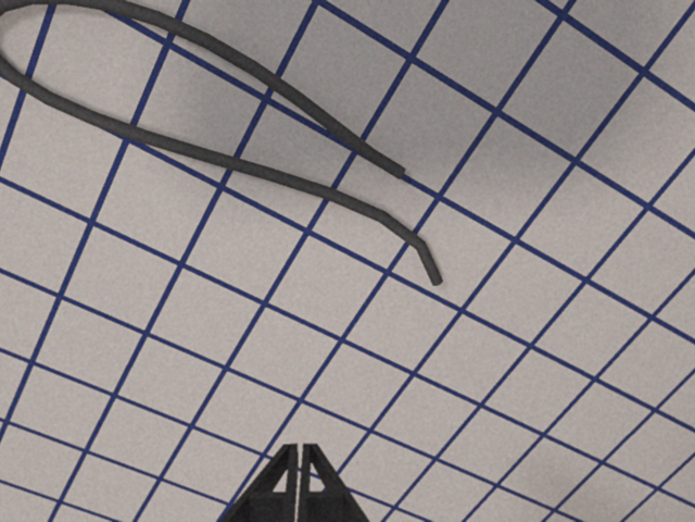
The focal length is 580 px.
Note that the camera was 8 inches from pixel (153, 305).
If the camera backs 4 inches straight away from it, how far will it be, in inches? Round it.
12 inches.
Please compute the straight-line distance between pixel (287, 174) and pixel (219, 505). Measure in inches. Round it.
About 6 inches.
